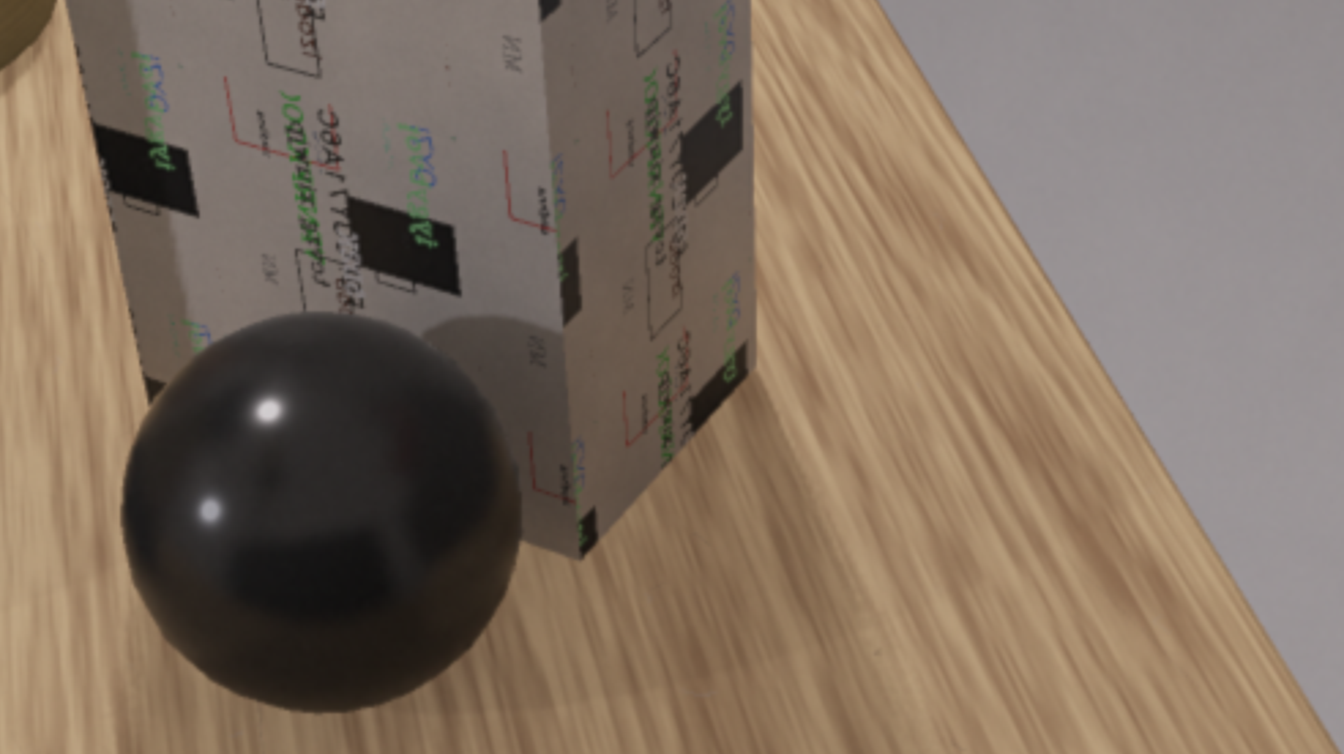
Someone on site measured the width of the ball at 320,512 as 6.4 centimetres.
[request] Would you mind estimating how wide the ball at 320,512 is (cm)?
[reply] 6.4 cm.
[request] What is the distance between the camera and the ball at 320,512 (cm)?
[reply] 39.5 cm.
